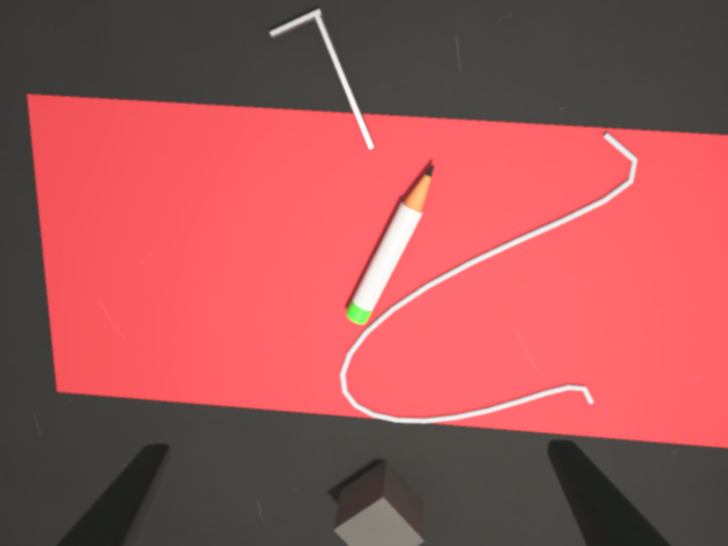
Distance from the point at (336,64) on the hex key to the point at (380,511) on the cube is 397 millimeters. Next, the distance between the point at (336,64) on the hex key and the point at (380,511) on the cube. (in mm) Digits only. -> 397
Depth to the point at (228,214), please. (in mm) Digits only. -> 600
